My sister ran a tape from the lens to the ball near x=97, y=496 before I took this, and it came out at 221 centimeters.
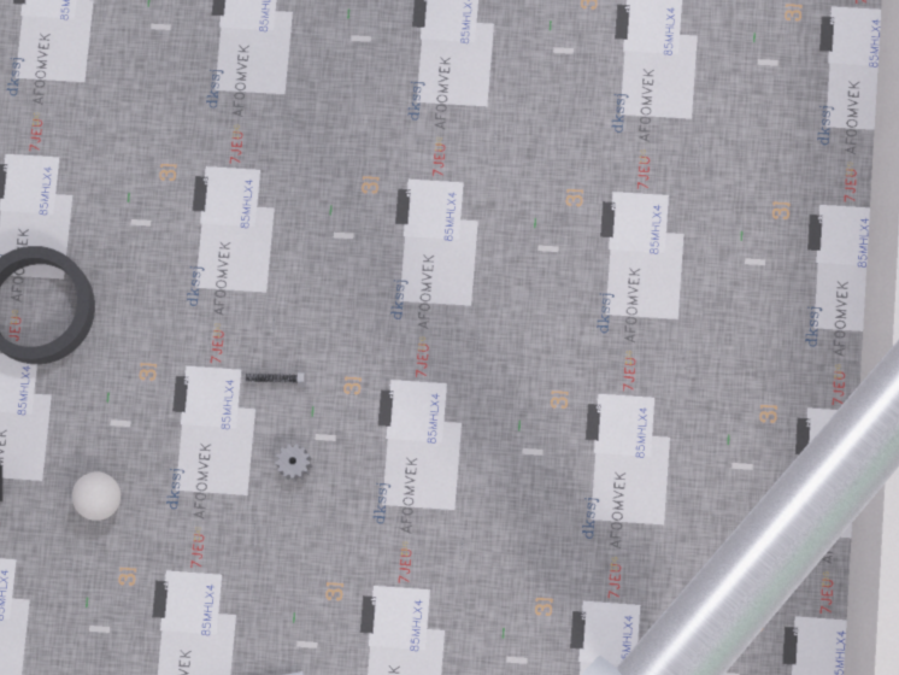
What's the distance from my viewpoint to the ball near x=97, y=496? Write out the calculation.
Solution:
Depth = 221.0 cm (from the question)
No estimate is needed, so the answer is 221.0 cm.
